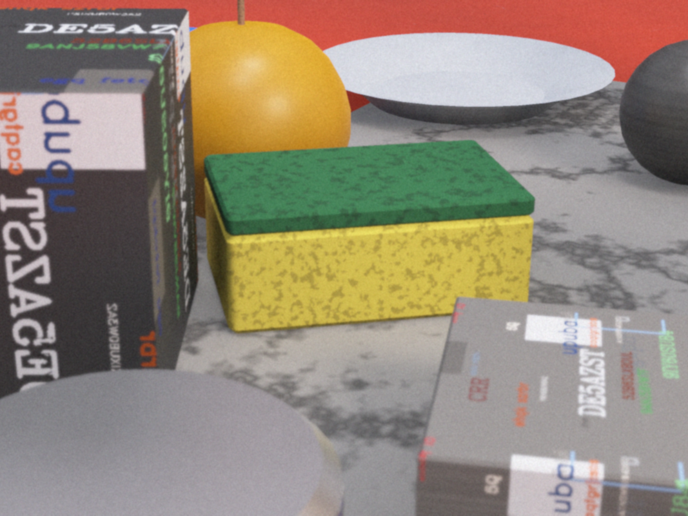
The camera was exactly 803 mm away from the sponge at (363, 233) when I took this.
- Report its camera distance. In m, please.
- 0.803 metres
